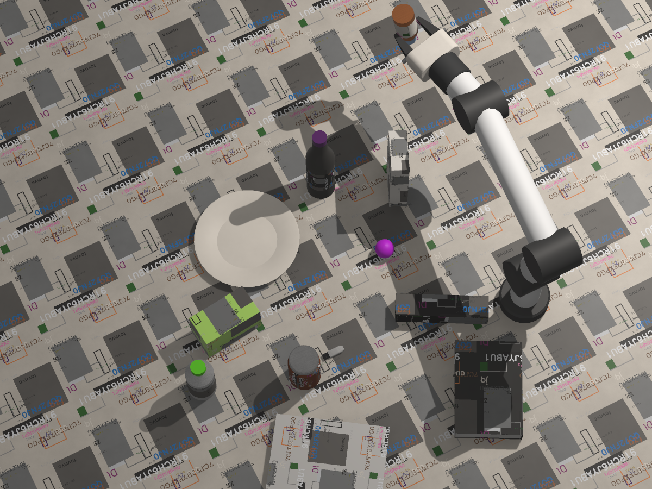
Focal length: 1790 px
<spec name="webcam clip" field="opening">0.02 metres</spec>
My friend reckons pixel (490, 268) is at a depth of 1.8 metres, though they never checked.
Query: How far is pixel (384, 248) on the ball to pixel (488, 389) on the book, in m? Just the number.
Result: 0.37
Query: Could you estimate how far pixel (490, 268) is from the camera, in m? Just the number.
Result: 3.7
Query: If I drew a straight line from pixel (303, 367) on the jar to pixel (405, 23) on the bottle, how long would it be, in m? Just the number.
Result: 0.71
